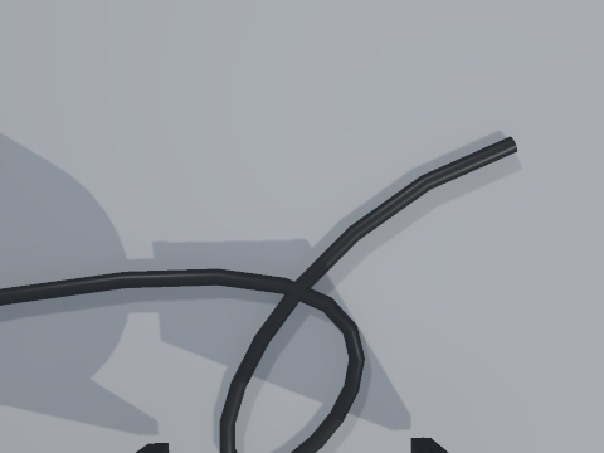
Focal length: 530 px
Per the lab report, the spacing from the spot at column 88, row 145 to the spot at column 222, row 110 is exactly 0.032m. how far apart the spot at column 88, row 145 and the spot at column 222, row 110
0.032m.

